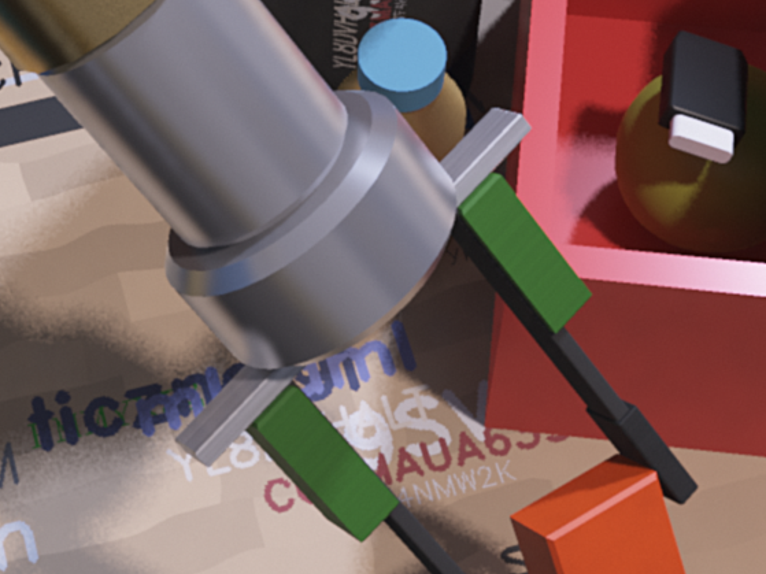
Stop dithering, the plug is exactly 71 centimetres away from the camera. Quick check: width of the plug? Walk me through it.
Depth = 71.0 cm (given)
Edge pixels: (661, 93), (746, 100)
Span in the image = sqrt((746 - 661)^2 + (100 - 93)^2) = 85 px
Focal length ≈ 2040 px
Physical span = depth * span in the image / focal length = 71.0 * 85 / 2040 = 3.0 cm
